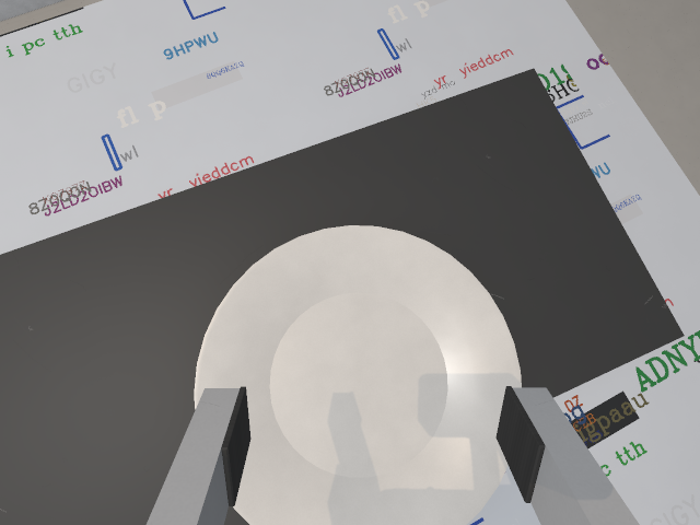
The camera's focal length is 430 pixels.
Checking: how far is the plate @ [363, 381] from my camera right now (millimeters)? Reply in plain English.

Close to 292 mm.

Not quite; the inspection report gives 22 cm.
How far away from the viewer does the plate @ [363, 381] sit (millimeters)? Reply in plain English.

It's 220 mm, as stated.

